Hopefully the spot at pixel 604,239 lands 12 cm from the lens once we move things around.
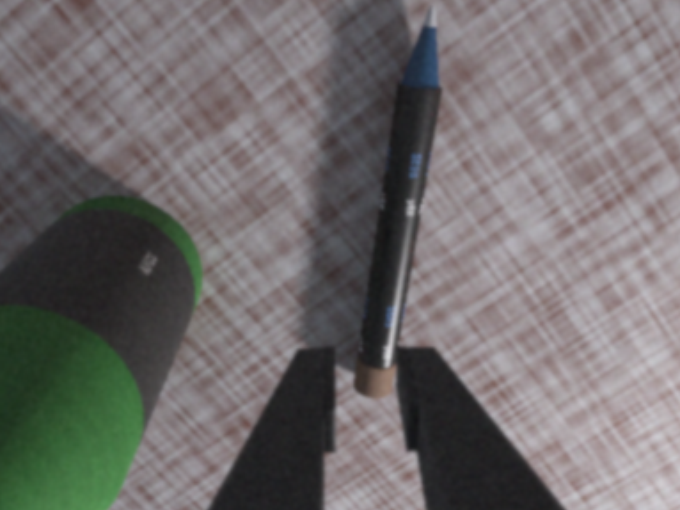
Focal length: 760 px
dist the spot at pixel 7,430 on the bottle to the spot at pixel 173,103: 12.7 cm
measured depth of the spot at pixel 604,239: 25.9 cm
